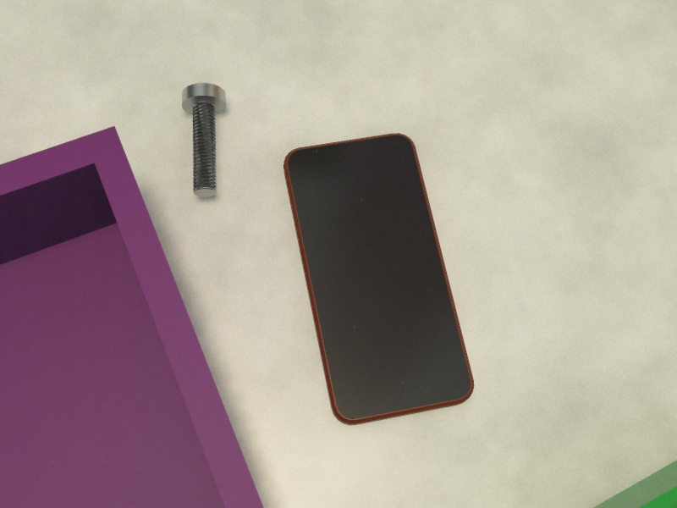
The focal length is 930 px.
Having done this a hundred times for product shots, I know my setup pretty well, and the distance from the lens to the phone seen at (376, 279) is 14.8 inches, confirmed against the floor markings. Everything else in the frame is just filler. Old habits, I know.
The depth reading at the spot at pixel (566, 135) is 16.2 inches.
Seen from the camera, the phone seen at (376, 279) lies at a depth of 14.8 inches.
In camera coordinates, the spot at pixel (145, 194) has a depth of 15.3 inches.
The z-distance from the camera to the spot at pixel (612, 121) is 16.3 inches.
